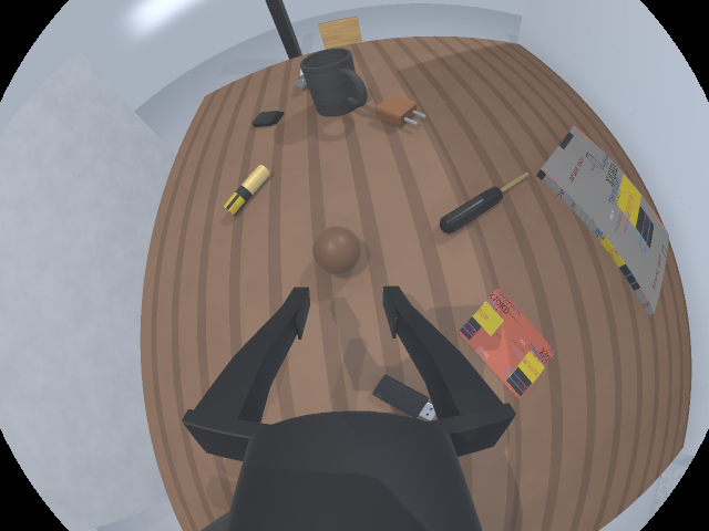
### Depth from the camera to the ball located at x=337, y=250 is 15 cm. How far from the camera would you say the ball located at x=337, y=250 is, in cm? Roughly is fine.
15 cm

